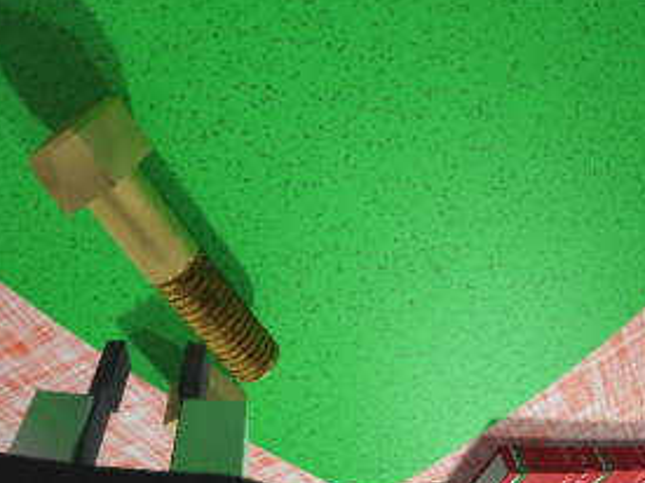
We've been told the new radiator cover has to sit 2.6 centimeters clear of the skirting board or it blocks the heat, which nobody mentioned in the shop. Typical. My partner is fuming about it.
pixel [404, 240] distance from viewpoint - 18.8 centimeters
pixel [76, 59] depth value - 14.6 centimeters
